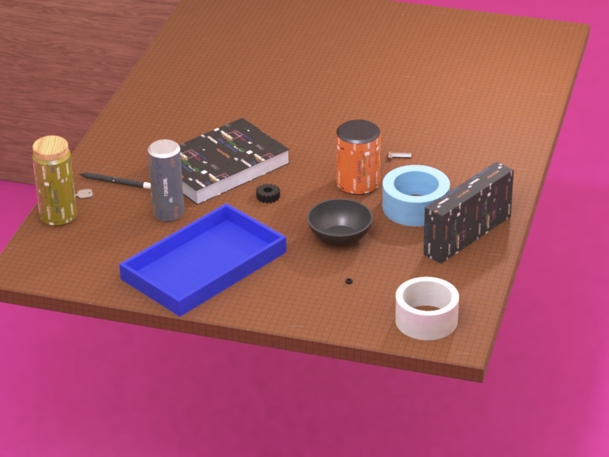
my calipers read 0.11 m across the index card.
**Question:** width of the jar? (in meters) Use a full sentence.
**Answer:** The width of the jar is 0.06 m.

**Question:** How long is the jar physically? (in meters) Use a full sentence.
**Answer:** Along its longest axis, the jar measures 0.15 m.

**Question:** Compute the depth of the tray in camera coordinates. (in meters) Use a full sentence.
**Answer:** The tray has a depth from the camera of 2.86 m.

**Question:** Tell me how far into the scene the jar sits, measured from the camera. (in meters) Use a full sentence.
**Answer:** The jar is at a depth of 2.89 m.

